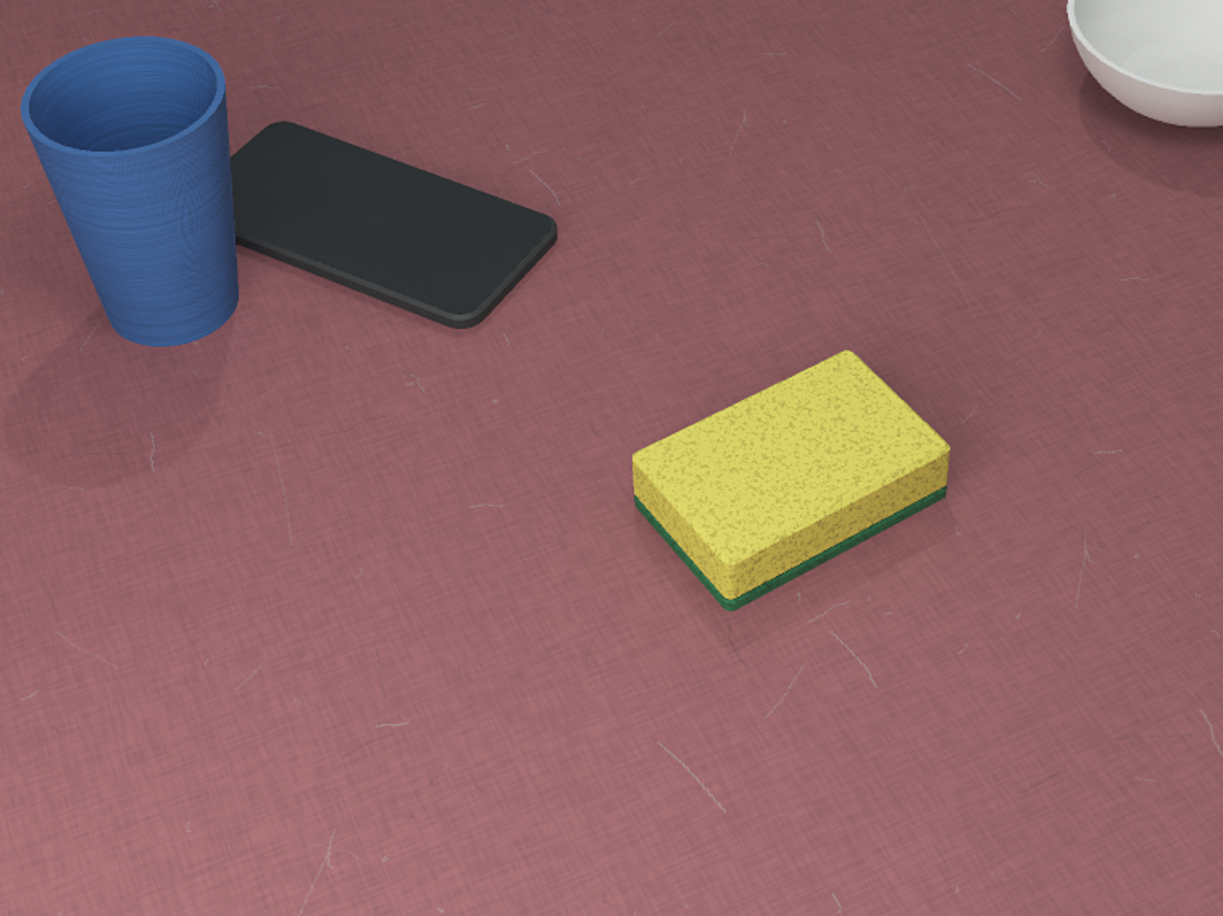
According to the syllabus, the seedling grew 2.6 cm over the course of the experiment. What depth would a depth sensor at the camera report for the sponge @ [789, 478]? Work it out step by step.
Physical span ≈ 7.1 cm
Endpoints: (750, 396), (835, 555)
Span in the image = sqrt((835 - 750)^2 + (555 - 396)^2) = 180 px
Focal length ≈ 2180 px
Depth = focal length * physical span / span in the image = 2180 * 7.1 / 180 = 86.0 cm
